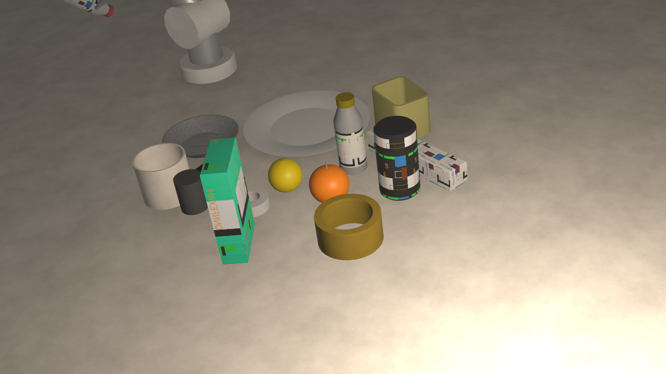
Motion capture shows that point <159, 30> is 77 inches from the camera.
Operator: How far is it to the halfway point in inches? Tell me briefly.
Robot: It works out to 38.5 inches.
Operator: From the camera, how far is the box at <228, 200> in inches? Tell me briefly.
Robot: That's 44.3 inches.
